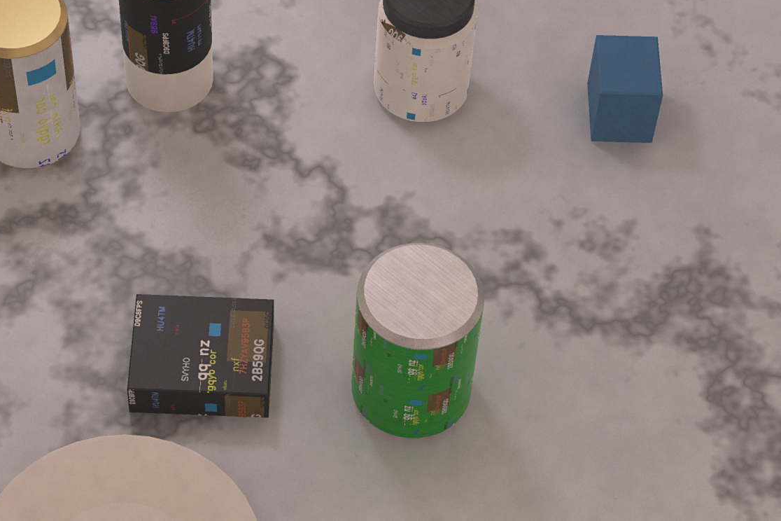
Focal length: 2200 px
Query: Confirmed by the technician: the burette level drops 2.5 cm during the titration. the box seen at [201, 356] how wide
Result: Approximately 9 cm
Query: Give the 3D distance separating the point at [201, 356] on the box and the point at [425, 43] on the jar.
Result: Approximately 25 cm
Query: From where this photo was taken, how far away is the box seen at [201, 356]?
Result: Approximately 134 cm
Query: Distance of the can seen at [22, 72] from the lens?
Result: Approximately 137 cm
